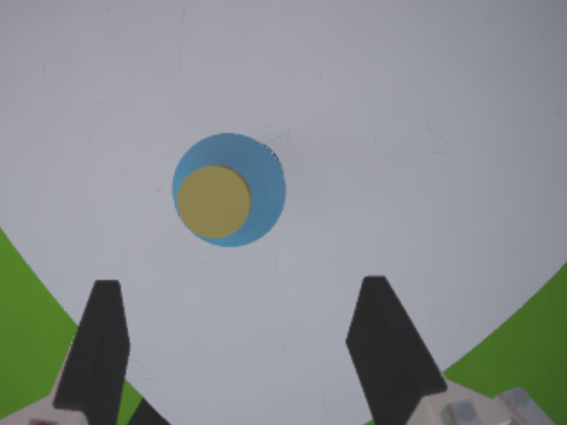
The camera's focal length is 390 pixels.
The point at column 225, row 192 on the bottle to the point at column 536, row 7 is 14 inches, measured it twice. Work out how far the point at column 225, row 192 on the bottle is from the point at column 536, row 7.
14 inches
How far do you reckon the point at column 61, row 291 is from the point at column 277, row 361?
approximately 8.5 inches
